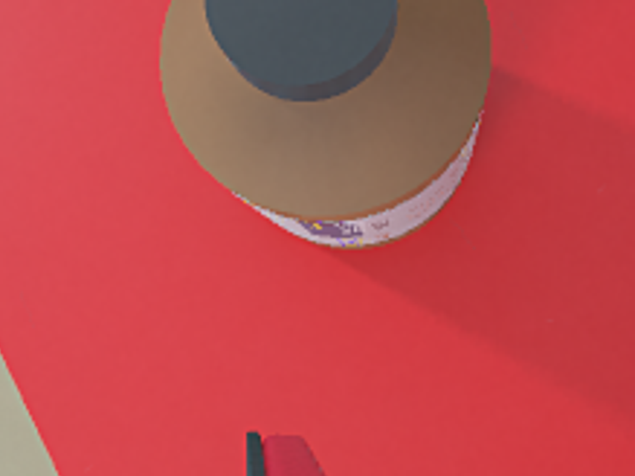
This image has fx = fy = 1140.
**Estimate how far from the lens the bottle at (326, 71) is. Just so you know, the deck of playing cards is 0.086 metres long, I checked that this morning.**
0.175 metres.

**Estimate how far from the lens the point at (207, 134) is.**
0.209 metres.

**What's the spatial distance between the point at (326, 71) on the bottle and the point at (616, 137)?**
0.144 metres.

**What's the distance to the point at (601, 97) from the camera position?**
0.3 metres.

